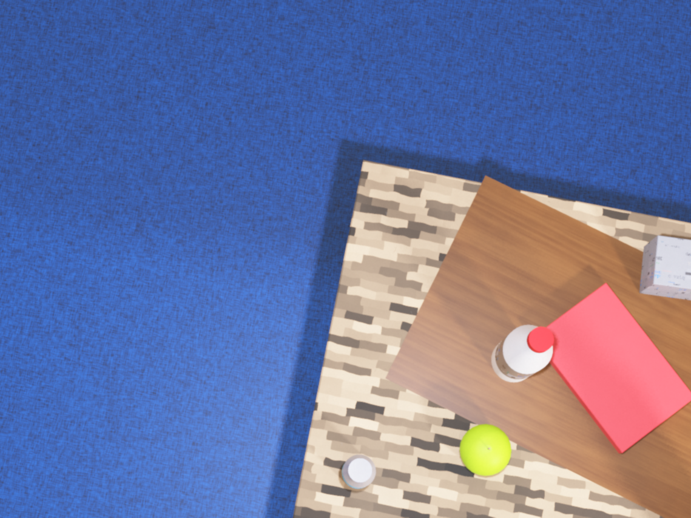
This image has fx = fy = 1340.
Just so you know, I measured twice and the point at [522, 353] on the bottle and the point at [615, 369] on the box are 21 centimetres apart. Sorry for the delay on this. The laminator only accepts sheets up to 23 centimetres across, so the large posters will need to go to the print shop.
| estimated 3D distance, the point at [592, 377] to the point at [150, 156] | 106 centimetres |
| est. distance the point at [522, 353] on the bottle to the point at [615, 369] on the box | 21 centimetres |
